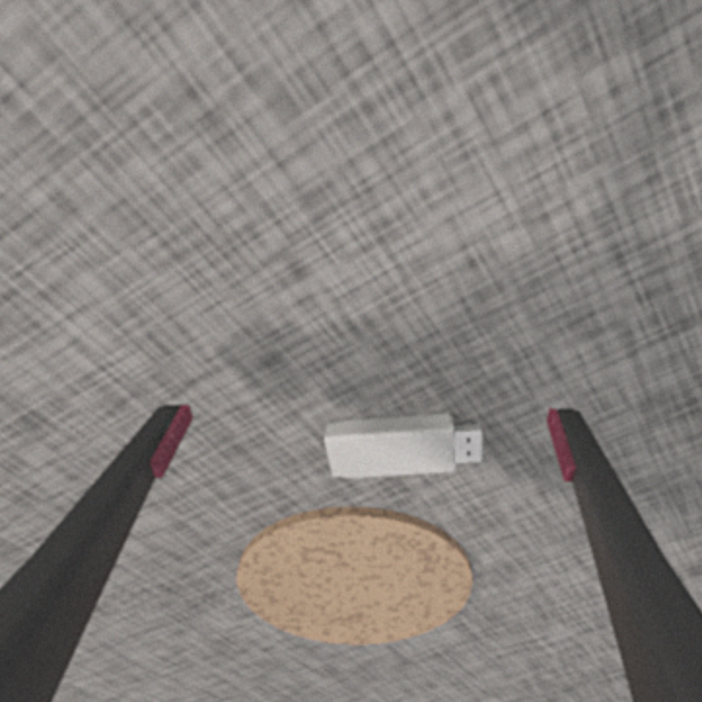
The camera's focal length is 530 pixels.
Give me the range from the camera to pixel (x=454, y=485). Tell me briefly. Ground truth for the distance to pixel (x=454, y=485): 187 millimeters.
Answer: Pixel (x=454, y=485) has a depth from the camera of 187 millimeters.
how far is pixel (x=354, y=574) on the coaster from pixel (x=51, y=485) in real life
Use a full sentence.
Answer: The vector from pixel (x=354, y=574) on the coaster to pixel (x=51, y=485) has a length of 114 millimeters.
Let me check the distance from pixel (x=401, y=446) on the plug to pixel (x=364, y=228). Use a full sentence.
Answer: The 3D distance between pixel (x=401, y=446) on the plug and pixel (x=364, y=228) comes to 70 millimeters.
